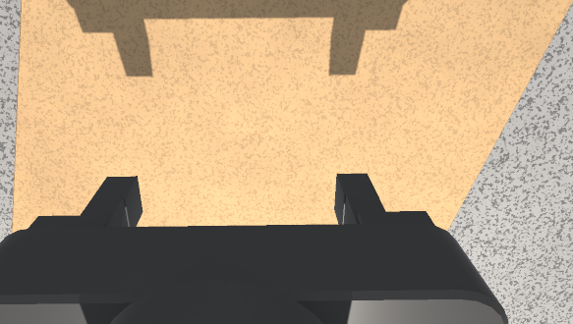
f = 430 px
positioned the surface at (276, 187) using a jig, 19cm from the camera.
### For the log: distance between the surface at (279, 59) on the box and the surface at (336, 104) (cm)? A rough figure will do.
I get 3cm.

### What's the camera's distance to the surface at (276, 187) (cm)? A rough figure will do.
Using the given value, 19cm.

